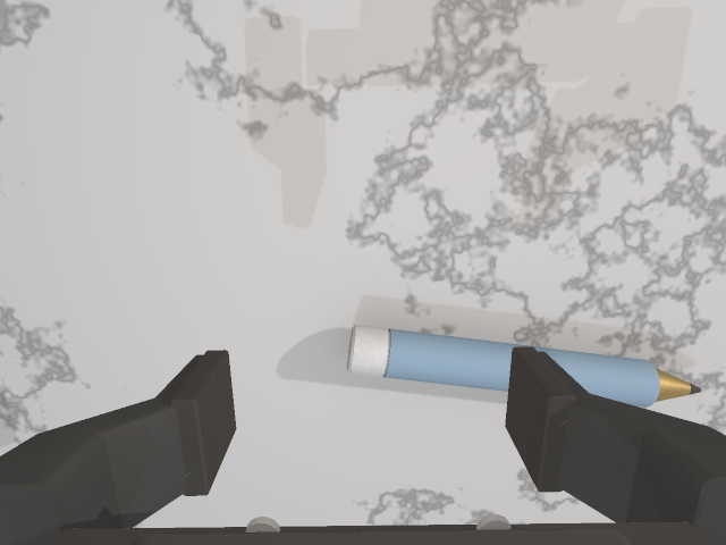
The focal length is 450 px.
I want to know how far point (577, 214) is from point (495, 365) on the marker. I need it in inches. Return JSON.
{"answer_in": 2.6}
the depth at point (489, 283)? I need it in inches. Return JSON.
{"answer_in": 7}
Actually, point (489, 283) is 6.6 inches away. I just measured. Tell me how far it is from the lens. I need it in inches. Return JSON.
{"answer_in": 6.6}
